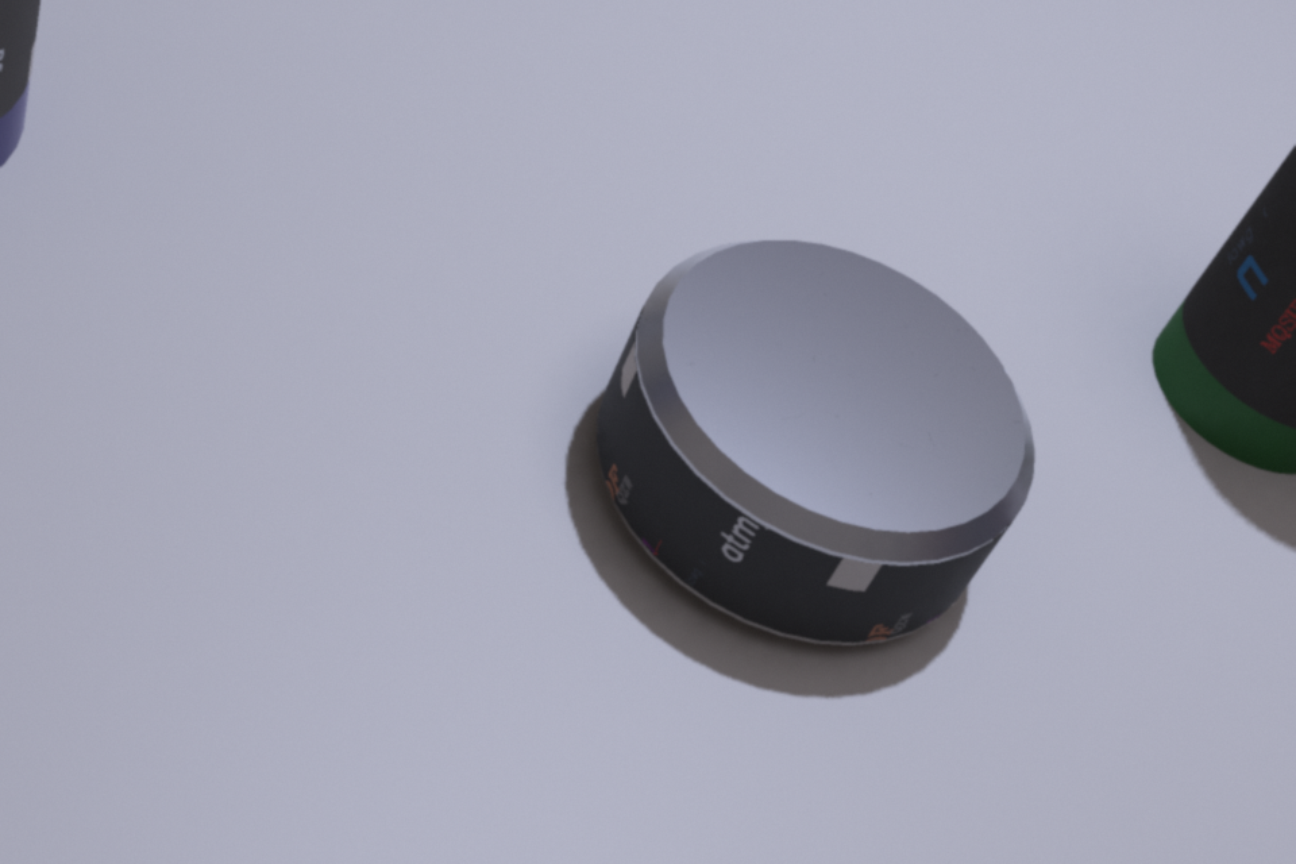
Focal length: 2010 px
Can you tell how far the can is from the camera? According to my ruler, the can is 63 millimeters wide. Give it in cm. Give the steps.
Actual size = 6.3 cm, as given
Endpoints: (633, 327), (987, 555)
Size in the image = sqrt((987 - 633)^2 + (555 - 327)^2) = 421 px
Depth = focal length * actual size / size in the image = 2010 * 6.3 / 421 = 30.1 cm
